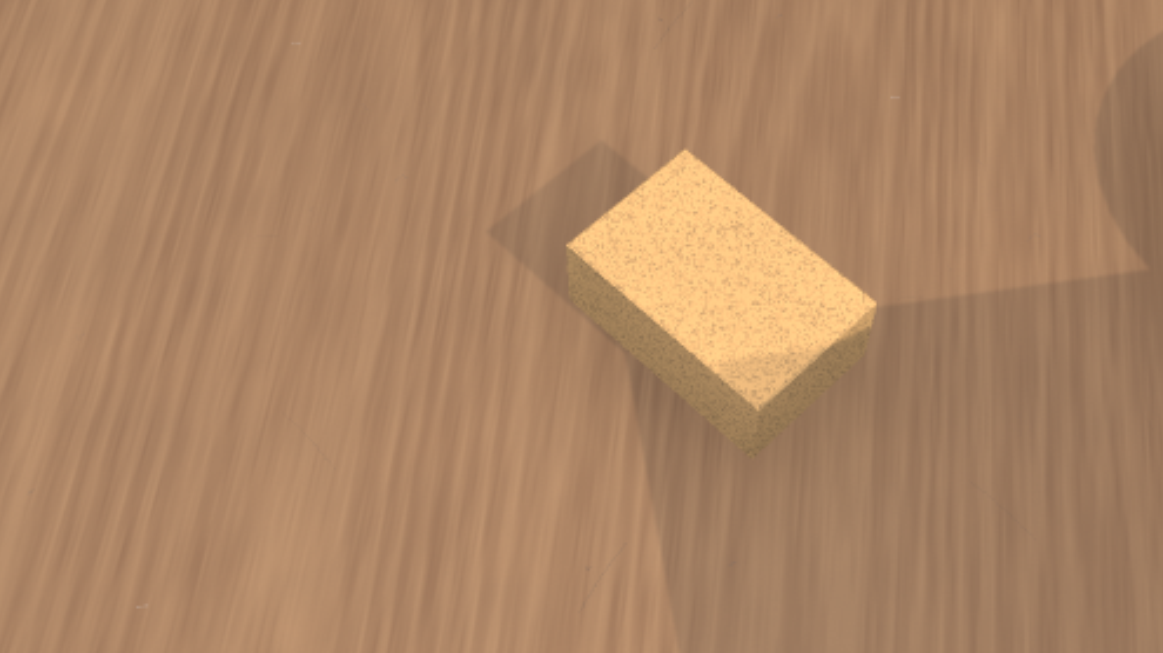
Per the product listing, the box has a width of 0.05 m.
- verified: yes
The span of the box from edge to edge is 0.05 m.
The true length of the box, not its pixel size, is 0.07 m.
